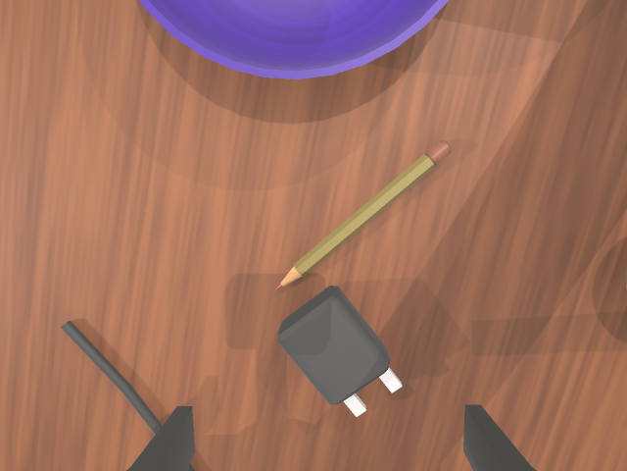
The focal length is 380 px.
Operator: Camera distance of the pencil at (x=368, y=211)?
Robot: about 0.182 m
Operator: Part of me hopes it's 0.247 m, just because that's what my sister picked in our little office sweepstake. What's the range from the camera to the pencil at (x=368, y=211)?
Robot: about 0.182 m
